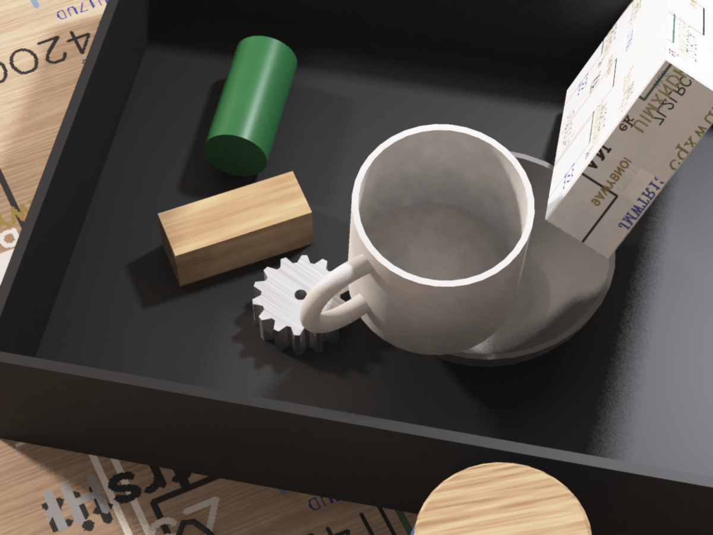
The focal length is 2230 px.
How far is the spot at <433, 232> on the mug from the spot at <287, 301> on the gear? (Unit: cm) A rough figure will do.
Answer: 9
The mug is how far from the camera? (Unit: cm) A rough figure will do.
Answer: 112
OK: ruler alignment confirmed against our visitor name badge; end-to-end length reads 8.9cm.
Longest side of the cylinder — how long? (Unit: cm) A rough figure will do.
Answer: 8
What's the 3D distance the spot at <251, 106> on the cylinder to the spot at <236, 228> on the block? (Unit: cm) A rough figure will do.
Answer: 8
